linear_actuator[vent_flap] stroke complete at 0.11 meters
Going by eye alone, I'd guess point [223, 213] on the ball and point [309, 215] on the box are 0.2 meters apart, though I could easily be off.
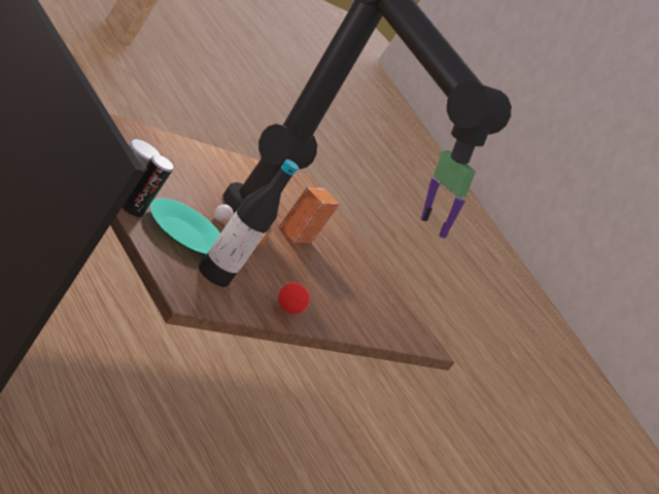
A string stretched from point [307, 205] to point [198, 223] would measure 0.34 meters.
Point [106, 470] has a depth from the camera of 2.85 meters.
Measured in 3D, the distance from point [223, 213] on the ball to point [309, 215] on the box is 0.25 meters.
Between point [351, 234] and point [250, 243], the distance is 0.78 meters.
